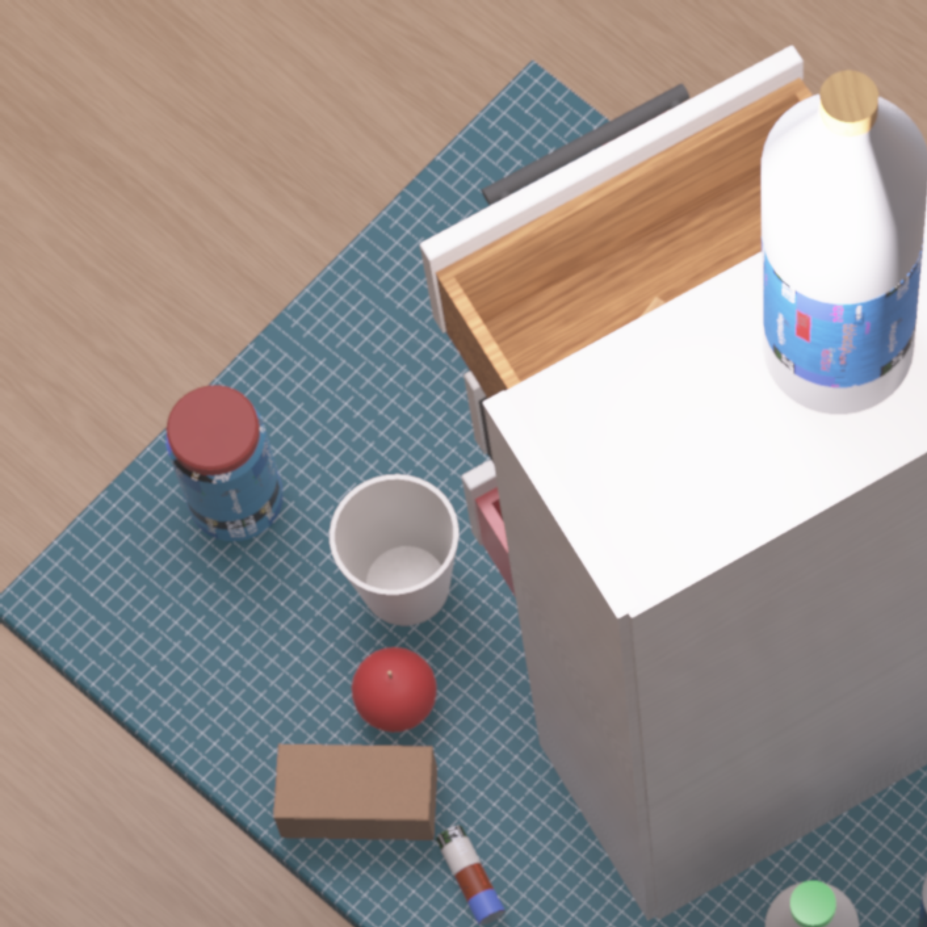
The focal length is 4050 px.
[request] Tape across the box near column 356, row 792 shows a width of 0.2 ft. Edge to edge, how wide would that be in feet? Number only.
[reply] 0.2
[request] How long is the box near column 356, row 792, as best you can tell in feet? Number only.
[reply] 0.3
